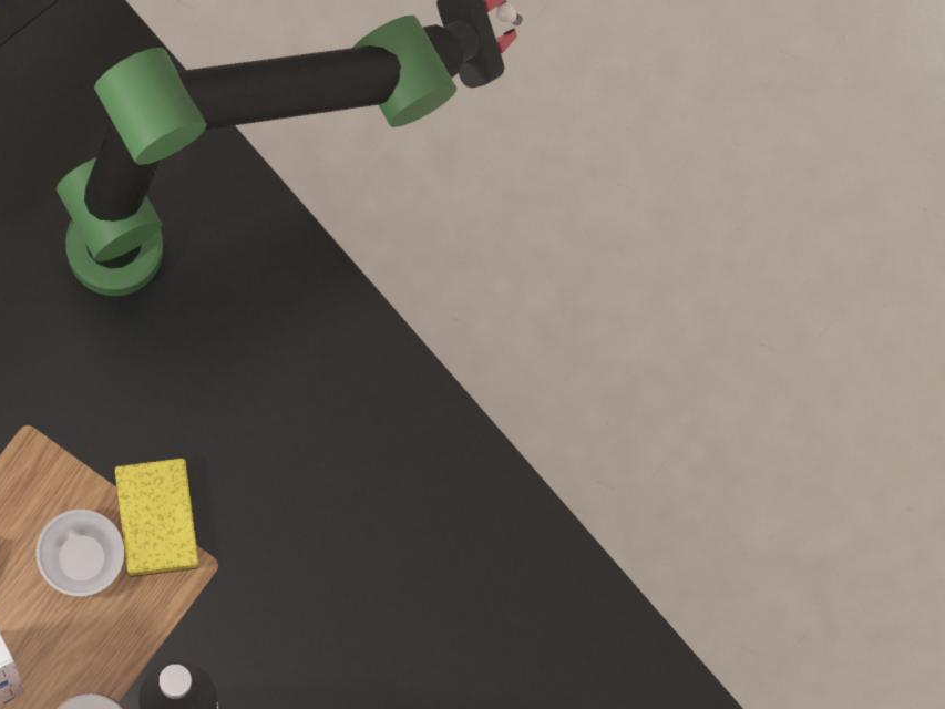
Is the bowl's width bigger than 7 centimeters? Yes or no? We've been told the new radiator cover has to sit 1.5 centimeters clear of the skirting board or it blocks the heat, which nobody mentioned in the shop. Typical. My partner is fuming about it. Yes
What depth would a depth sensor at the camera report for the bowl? The depth of the bowl is 439 centimeters.
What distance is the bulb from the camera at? The range from the camera to the bulb is 439 centimeters.
